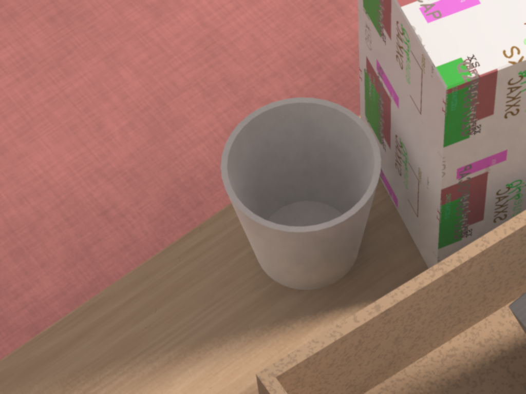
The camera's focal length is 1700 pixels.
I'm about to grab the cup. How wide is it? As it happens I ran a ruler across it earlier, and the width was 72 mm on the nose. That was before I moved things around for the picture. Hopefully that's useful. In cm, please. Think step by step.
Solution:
True size = 7.2 cm, as given
There's nothing to calculate: the width is 7.2 cm.
